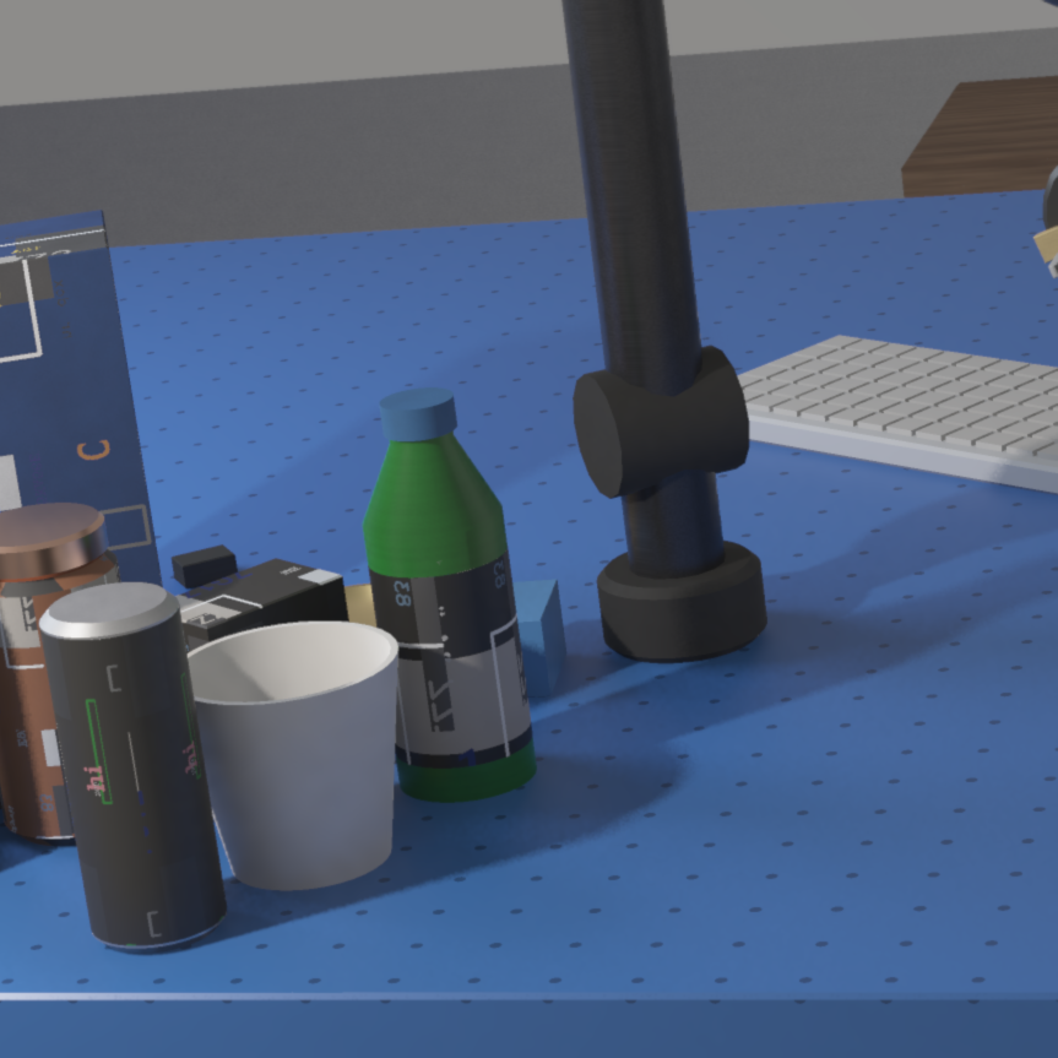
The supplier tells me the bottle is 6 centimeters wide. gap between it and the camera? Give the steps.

Physical size ≈ 6.0 cm (given)
Edge pixels: (374, 604), (512, 585)
Size in pixels = √((512 - 374)² + (604 - 585)²) = 139 px
Focal length ≈ 4180 px
Depth = focal length · physical size / size in pixels = 4180 · 6.0 / 139 = 180.4 cm
